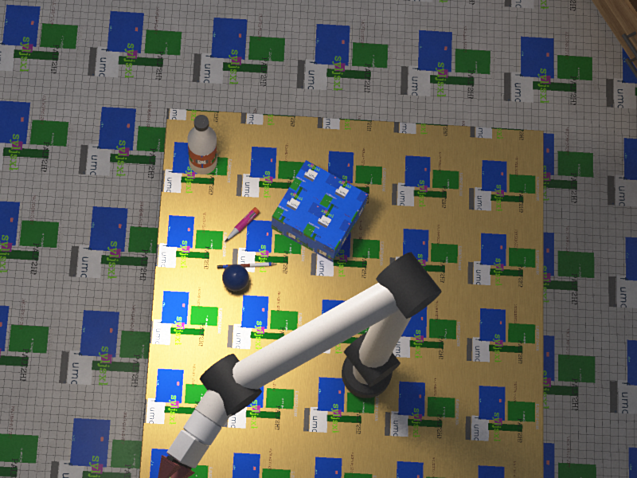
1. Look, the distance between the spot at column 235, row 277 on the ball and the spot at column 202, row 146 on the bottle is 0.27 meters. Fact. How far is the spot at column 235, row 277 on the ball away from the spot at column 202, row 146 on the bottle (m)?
0.27 meters
